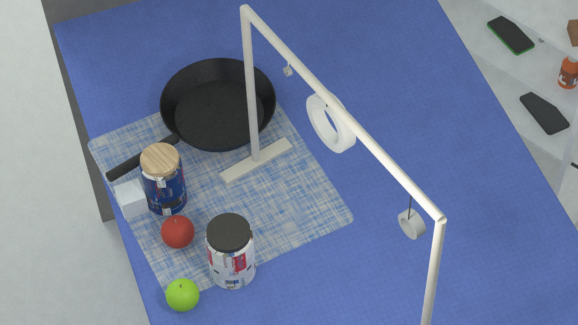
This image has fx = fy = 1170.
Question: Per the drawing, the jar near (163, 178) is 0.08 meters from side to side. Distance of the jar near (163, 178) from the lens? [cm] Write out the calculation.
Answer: Physical size = 8.0 cm (as stated)
Edge pixels: (143, 182), (183, 175)
Apparent size = √((183 - 143)² + (182 - 175)²) = 41 px
Distance from the camera = focal length · physical size / apparent size = 1170 · 8.0 / 41 = 228.3 cm
